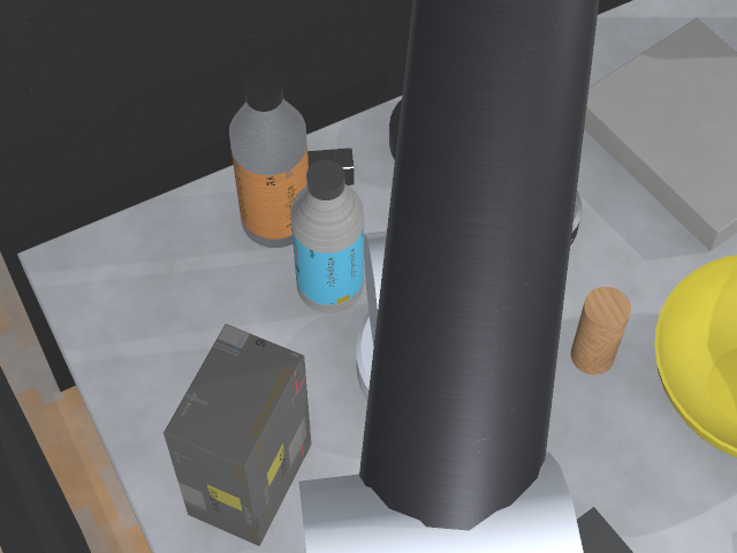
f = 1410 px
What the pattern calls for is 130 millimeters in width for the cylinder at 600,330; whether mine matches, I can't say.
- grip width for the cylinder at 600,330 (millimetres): 36
